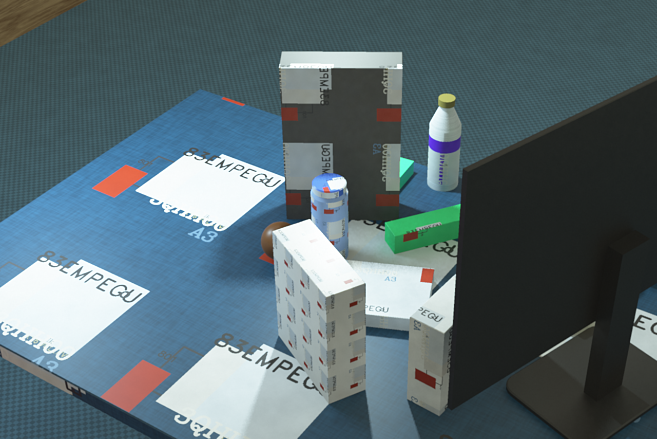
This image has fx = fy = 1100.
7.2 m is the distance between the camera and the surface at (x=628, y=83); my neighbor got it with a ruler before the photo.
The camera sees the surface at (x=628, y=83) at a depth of 7.2 m.
